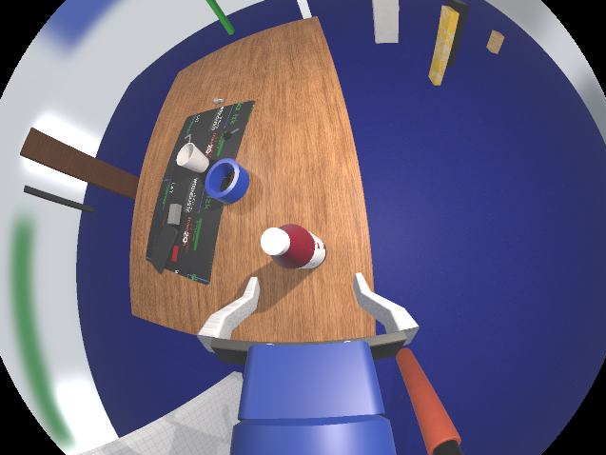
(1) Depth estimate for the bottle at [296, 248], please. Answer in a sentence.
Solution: It's roughly 24.4 cm from the lens.
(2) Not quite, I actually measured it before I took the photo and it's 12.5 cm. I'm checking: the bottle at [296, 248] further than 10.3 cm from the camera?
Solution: yes
